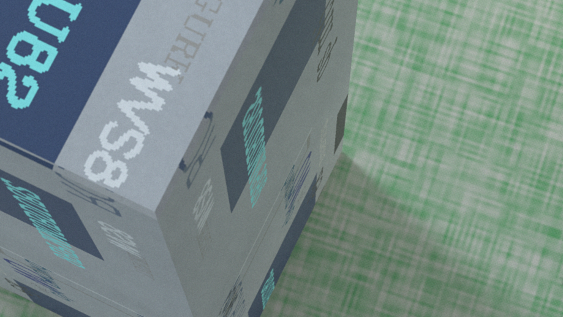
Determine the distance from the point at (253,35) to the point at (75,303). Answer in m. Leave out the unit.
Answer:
0.175
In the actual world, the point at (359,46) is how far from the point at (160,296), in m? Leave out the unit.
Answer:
0.172
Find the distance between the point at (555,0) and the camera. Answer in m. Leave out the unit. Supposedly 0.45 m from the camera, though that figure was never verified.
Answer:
0.485
